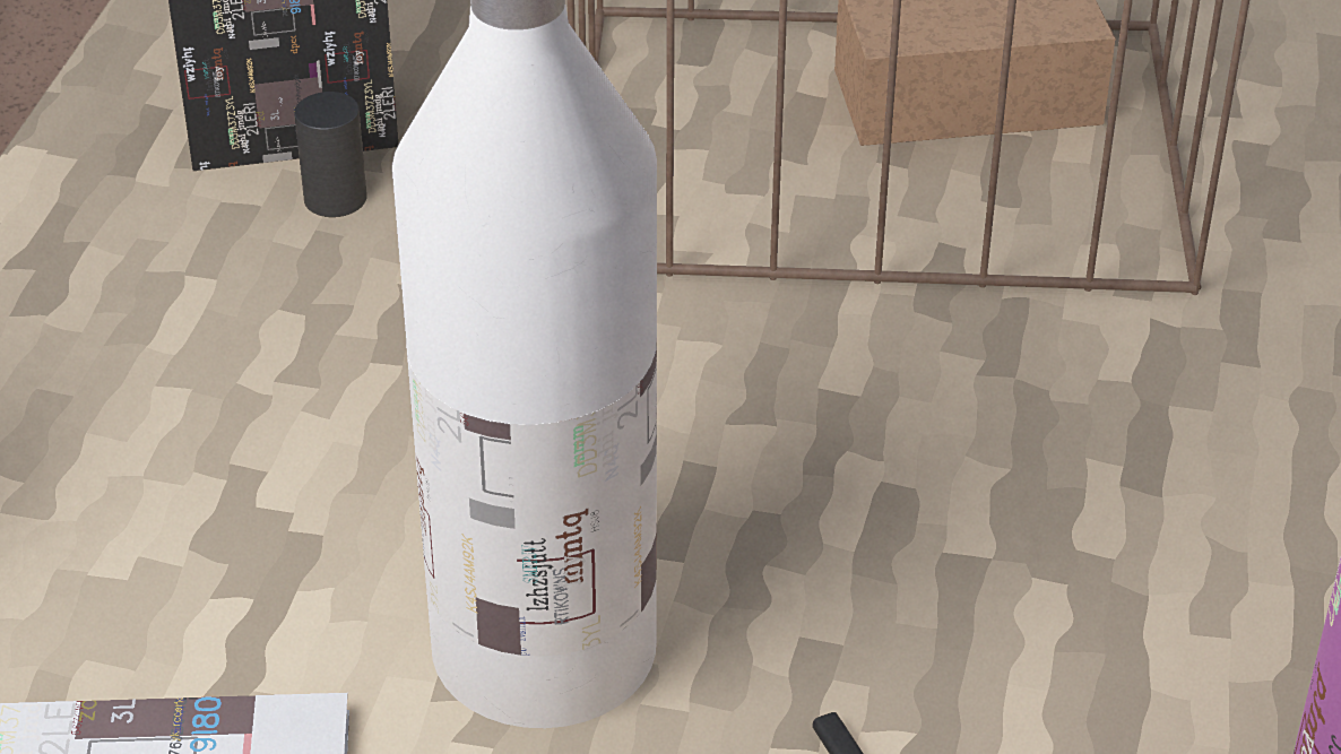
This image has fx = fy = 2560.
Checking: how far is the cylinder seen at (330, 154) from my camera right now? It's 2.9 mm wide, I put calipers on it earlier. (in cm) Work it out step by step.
2.9 mm can't be right, so I'll go by the picture.
Physical size ~ 2.9 cm
Opposite edges: (300, 157), (362, 151)
Size in the image = sqrt((362 - 300)**2 + (157 - 151)**2) = 62 px
Depth = focal length * physical size / size in the image = 2560 * 2.9 / 62 = 119.7 cm
